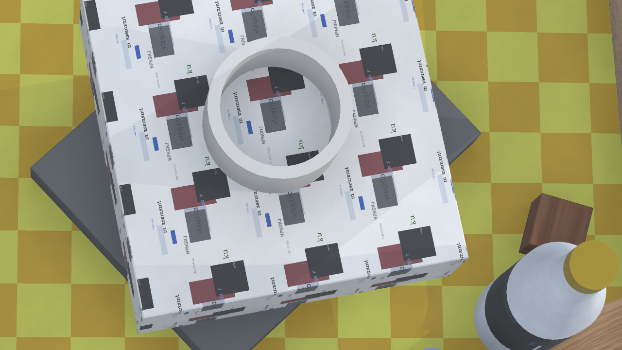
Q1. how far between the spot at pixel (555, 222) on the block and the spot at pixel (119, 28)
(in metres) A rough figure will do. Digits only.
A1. 0.3

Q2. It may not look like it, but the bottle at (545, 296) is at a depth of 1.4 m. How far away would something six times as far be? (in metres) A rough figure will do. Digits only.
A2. 8.4

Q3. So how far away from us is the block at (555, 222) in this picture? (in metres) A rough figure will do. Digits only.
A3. 1.5

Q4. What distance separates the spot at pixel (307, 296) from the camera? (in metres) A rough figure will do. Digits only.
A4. 1.5

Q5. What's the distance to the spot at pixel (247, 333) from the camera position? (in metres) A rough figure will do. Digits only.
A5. 1.5

